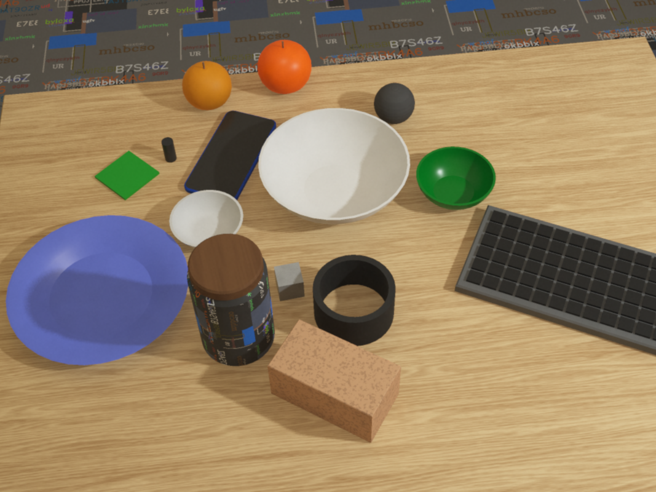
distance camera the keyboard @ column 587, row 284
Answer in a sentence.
The camera is separated from the keyboard @ column 587, row 284 by 1040 millimetres.
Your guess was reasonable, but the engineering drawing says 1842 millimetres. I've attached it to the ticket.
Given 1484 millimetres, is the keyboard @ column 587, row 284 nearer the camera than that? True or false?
False.
